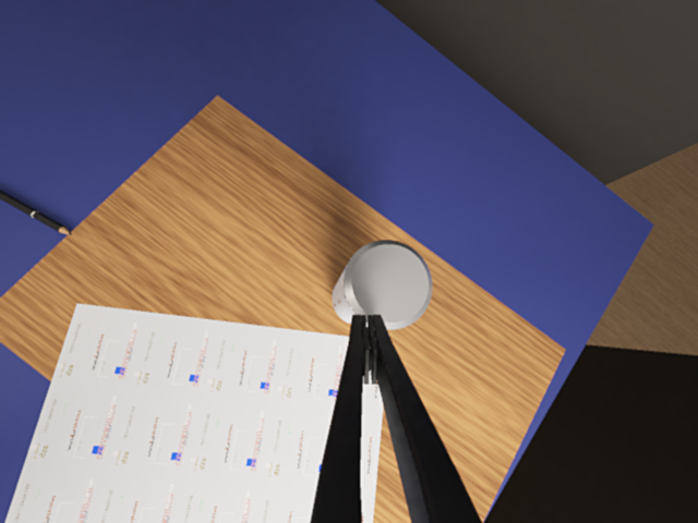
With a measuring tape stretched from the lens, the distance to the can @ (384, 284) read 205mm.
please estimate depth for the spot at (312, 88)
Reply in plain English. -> The distance from the camera to the spot at (312, 88) is 432mm.
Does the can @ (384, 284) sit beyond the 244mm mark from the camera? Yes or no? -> No
